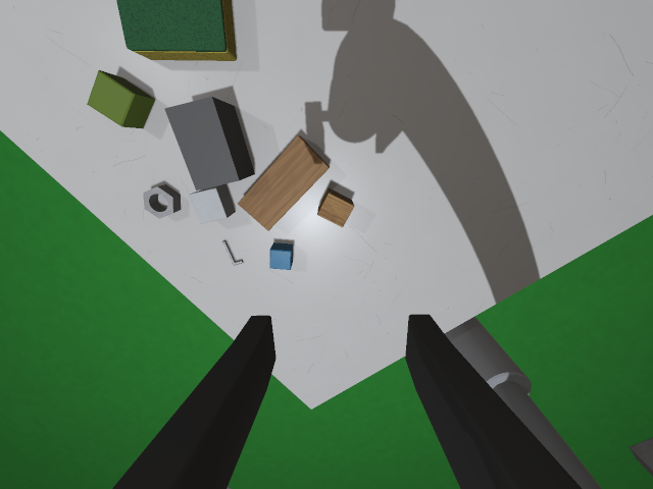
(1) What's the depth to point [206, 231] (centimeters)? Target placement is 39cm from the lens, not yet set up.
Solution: approx. 39.4cm
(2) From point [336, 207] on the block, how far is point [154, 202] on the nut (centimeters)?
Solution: approx. 25.2cm
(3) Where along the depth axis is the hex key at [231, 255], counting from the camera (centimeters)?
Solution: approx. 40.3cm
